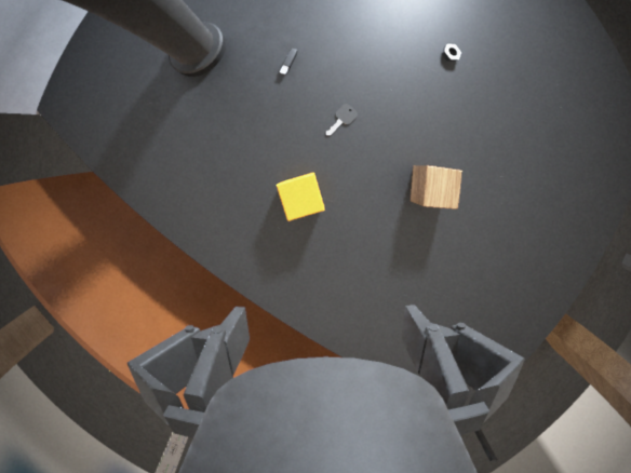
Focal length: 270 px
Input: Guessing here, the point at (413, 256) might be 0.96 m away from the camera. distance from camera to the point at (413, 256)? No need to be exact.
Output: ~0.4 m.
